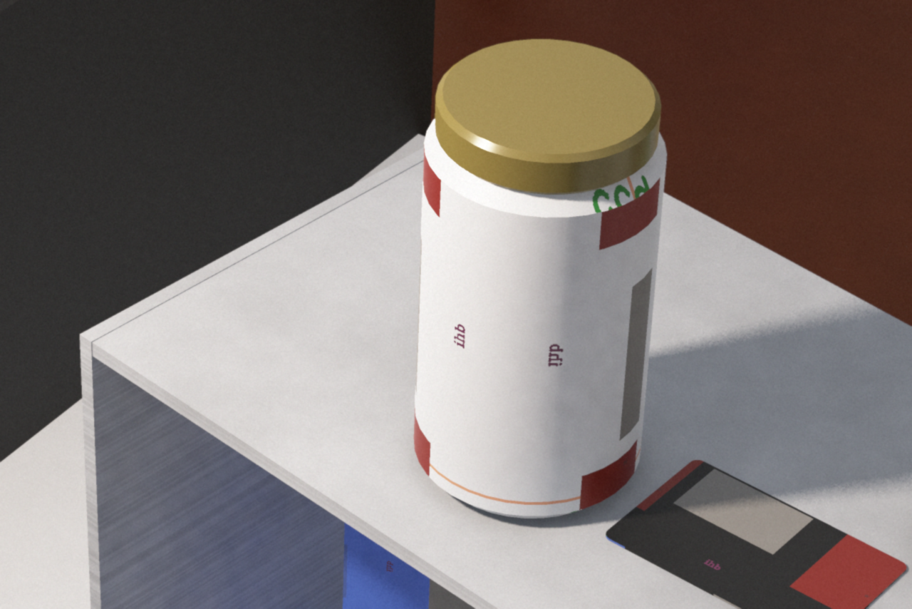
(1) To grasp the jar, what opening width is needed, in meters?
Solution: 0.076 m
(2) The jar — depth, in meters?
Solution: 1.021 m
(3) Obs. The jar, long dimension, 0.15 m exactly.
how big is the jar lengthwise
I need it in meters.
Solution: 0.15 m
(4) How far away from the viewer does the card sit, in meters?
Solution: 1.028 m
